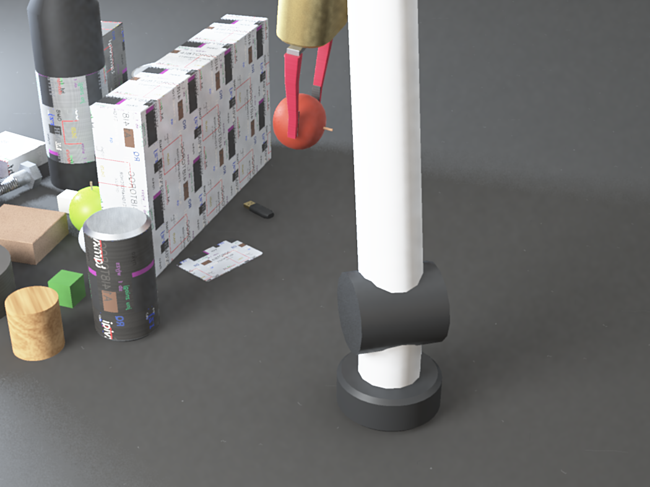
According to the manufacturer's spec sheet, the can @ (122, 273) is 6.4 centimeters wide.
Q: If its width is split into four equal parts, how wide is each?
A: 1.6 centimeters
